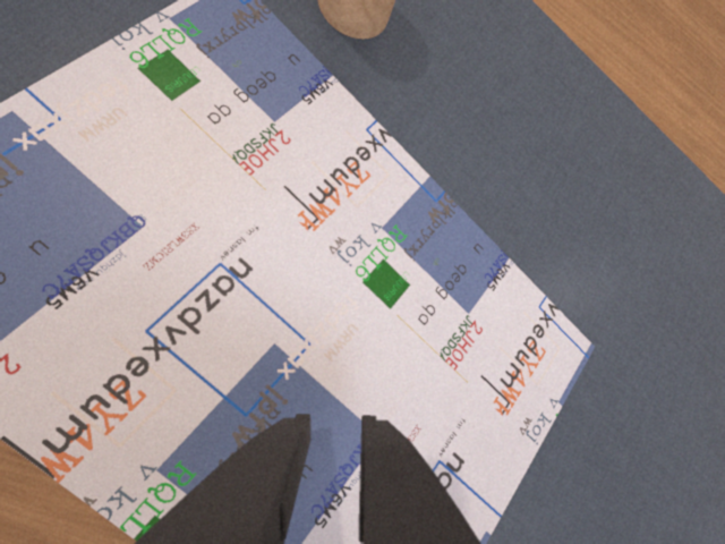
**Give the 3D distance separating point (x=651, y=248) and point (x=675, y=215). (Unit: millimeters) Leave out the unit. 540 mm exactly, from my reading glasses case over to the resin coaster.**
40

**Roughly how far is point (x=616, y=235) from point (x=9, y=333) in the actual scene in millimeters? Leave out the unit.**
325

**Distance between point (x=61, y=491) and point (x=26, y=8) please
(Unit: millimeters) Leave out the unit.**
201

